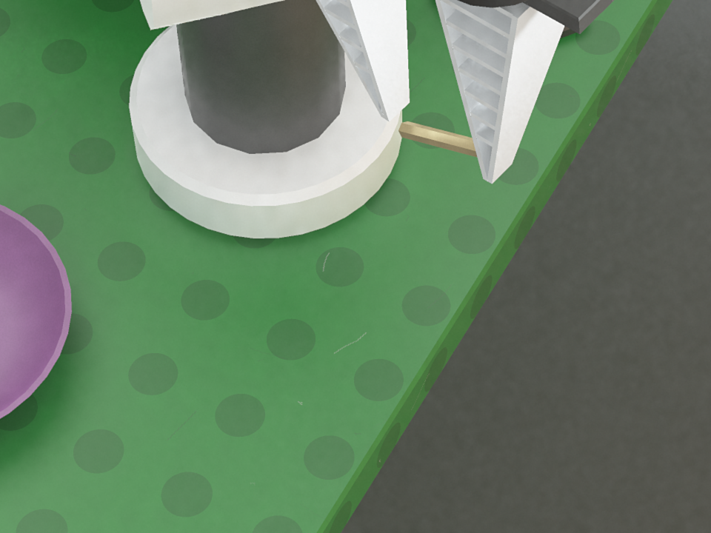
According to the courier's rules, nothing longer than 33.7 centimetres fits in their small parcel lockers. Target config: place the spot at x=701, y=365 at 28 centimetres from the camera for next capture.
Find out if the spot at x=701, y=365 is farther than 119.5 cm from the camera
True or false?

True.

